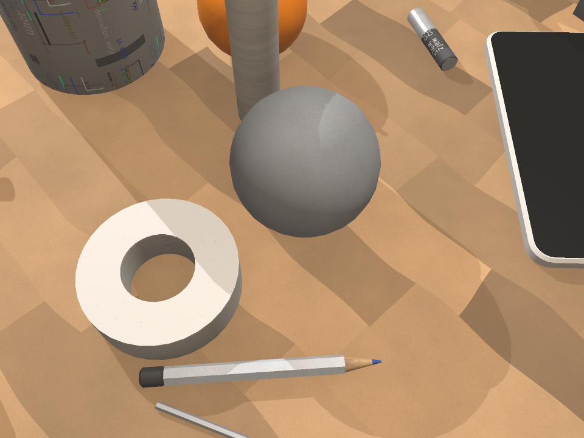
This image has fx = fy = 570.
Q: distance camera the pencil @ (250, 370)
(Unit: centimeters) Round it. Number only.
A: 23
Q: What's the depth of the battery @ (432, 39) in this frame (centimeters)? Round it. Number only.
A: 33
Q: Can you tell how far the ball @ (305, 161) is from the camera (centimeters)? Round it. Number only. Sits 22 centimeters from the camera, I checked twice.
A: 22
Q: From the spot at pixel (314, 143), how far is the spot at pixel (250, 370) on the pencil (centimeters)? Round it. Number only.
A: 9
